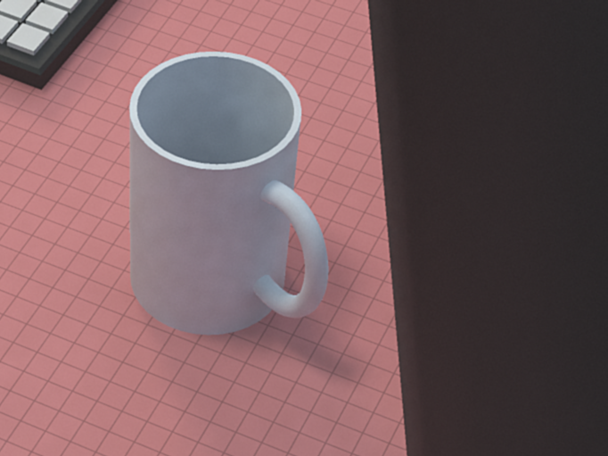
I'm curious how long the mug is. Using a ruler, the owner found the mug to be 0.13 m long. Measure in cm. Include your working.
Real size = 13.0 cm, as given
No estimate is needed, so the answer is 13.0 cm.
